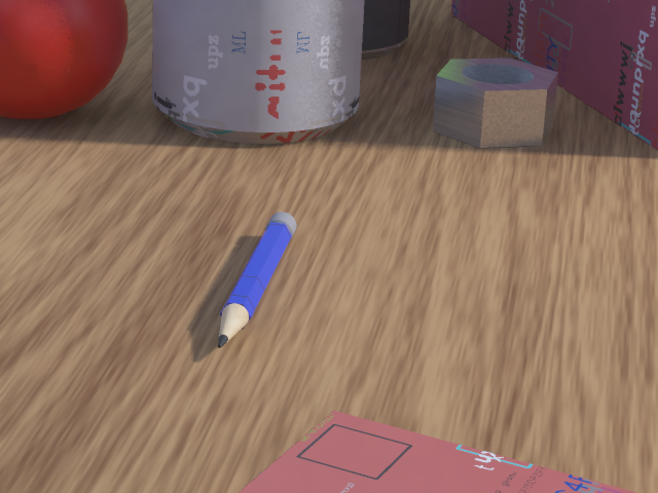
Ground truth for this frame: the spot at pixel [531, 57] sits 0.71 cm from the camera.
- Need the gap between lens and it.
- That 0.71 cm doesn't fit this picture. I'd estimate 0.71 metres.
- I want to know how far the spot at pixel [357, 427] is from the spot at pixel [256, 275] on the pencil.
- 0.13 metres
